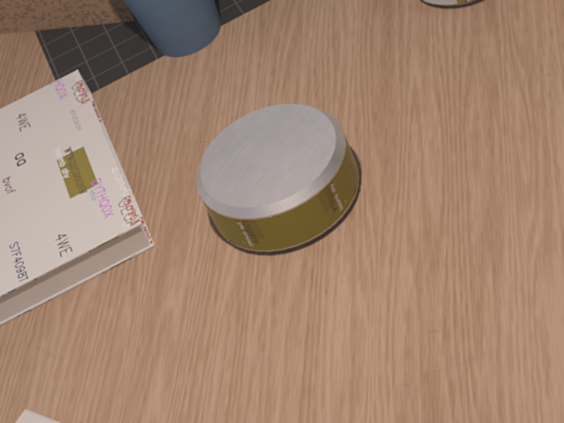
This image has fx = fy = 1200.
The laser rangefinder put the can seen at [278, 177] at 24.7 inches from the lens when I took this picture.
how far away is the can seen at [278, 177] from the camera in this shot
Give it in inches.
24.7
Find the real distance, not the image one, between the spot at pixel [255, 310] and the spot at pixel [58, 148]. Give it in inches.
7.5
